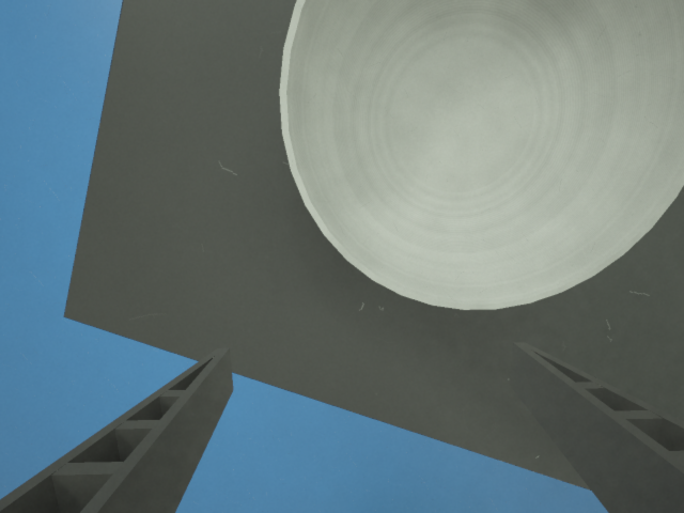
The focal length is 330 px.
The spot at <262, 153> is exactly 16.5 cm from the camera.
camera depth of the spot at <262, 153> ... 16.5 cm
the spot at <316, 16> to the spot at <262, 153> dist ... 6.4 cm
